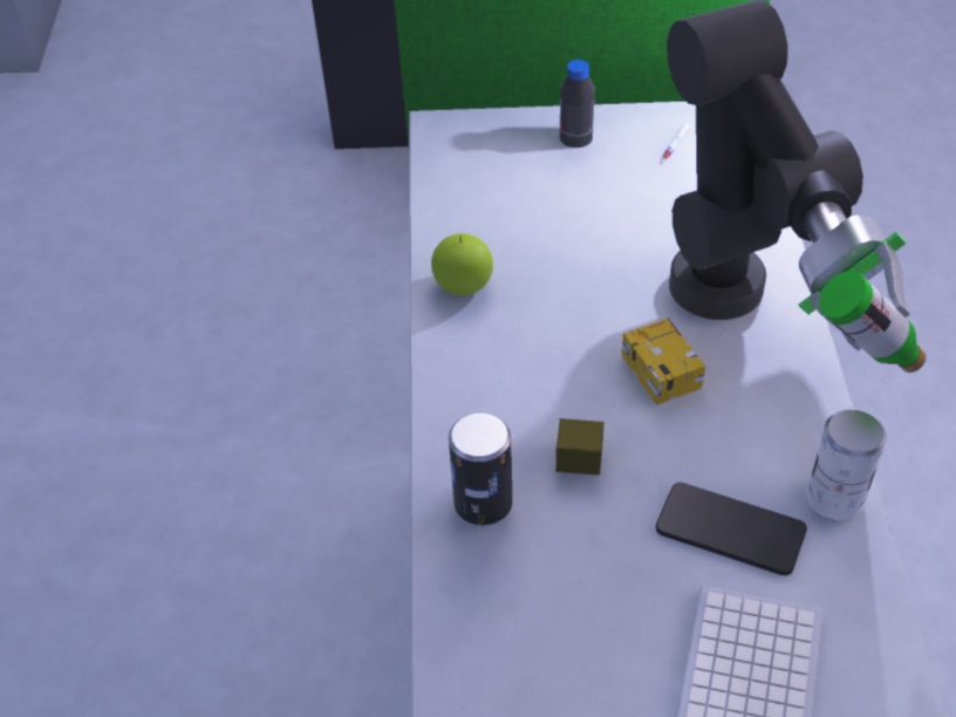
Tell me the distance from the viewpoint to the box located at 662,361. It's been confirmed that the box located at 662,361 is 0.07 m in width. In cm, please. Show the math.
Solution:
Real span = 7.0 cm, as given
Endpoints: (638, 377), (687, 343)
Span in pixels = √((687 − 638)² + (377 − 343)²) = 60 px
Focal length ≈ 1230 px
Distance from the camera = focal length × real span / span in pixels = 1230 × 7.0 / 60 = 143.5 cm
